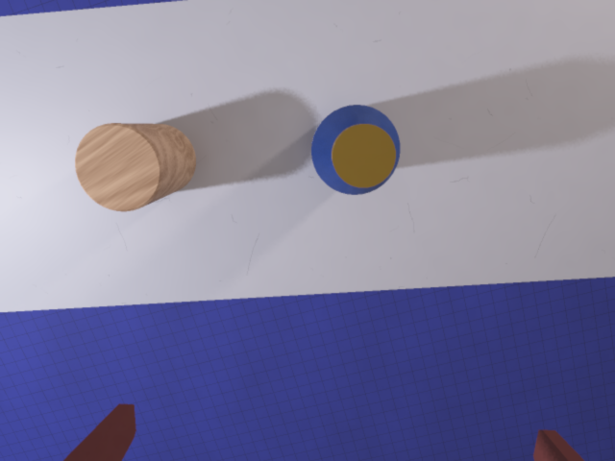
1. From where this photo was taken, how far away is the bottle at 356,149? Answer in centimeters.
approximately 19.7 centimeters
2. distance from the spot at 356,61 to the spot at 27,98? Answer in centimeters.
approximately 26.7 centimeters
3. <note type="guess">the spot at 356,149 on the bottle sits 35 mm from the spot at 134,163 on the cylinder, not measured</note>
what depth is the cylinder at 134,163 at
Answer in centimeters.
approximately 26.9 centimeters
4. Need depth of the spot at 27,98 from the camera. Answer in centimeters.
approximately 33.9 centimeters
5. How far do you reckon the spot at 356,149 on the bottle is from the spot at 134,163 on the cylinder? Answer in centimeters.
approximately 15.3 centimeters
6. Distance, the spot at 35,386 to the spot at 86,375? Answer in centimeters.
approximately 5.4 centimeters
